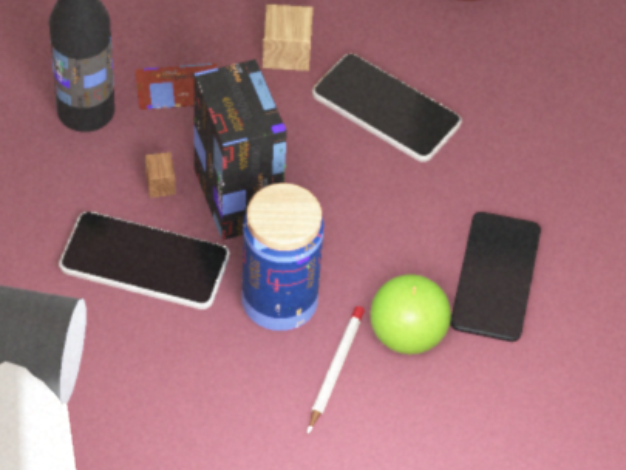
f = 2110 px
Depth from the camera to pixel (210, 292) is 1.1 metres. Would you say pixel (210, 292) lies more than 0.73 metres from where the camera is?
Yes.
